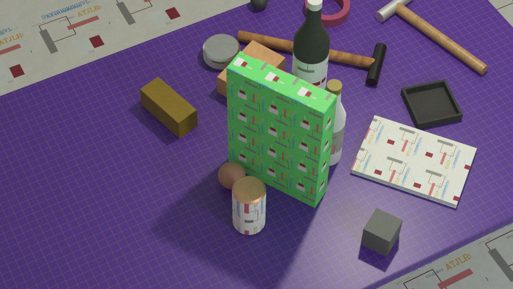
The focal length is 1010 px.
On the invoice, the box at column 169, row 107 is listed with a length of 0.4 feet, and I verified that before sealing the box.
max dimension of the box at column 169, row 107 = 0.4 feet
